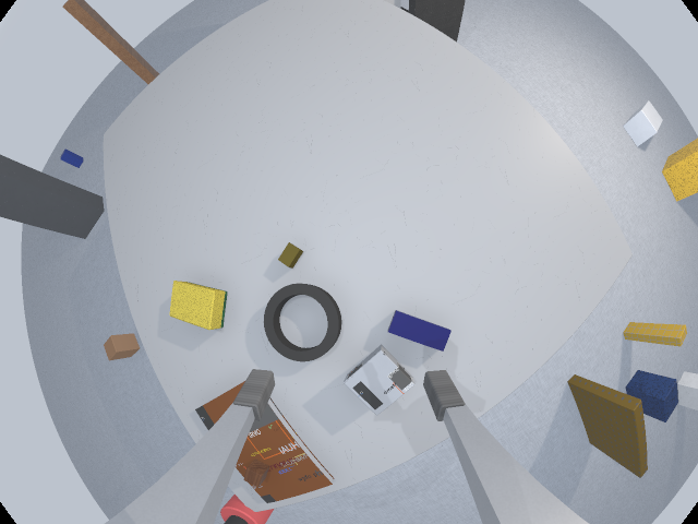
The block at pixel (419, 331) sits 32 centimeters from the camera.
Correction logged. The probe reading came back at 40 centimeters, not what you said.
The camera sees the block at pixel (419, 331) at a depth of 40 centimeters.
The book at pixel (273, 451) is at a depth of 41 centimeters.
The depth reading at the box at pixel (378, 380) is 38 centimeters.
